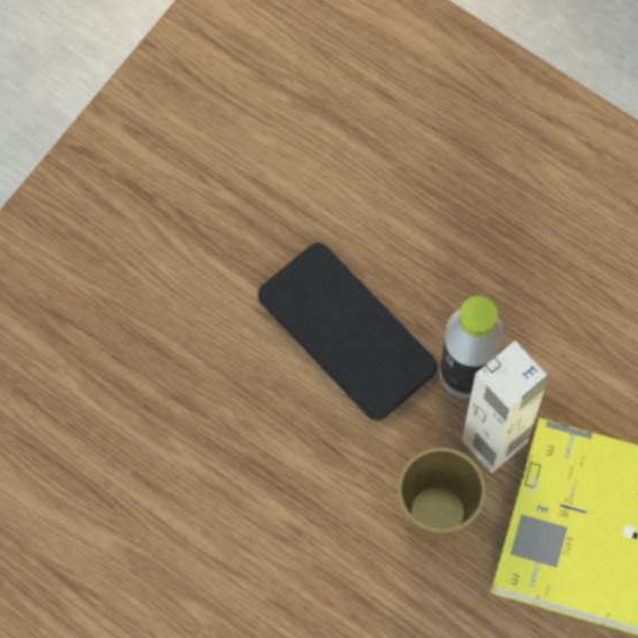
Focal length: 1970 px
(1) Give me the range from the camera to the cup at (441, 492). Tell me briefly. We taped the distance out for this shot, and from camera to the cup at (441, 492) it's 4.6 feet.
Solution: The cup at (441, 492) sits 4.6 feet from the camera.
